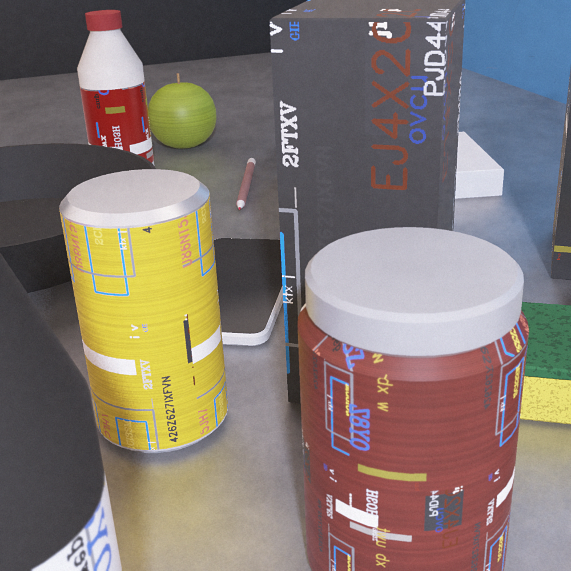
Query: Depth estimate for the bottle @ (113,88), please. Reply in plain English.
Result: Close to 70.3 cm.
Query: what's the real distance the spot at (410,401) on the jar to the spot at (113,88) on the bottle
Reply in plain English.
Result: I'd say 53.5 cm.
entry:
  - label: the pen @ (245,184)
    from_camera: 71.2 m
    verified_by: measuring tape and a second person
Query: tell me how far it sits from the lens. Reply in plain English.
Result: That 71.2 m doesn't fit this picture. I'd estimate 71.2 cm.
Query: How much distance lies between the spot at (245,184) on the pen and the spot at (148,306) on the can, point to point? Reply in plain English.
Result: Somewhere around 37.6 cm.
